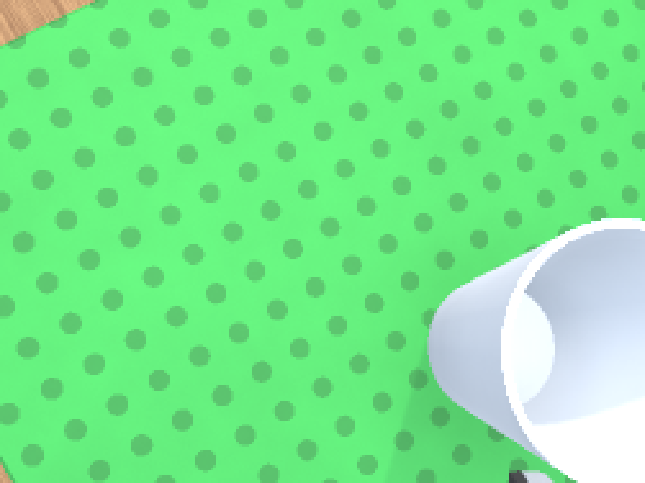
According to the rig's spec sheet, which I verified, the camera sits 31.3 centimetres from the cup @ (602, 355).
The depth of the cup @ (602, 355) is 31.3 centimetres.
